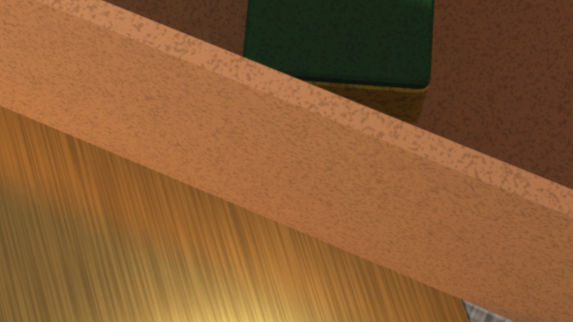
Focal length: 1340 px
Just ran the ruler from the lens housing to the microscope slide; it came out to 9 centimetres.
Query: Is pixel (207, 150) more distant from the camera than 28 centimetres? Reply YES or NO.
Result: YES.
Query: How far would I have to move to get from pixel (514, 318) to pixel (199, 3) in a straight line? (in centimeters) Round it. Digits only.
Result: 15
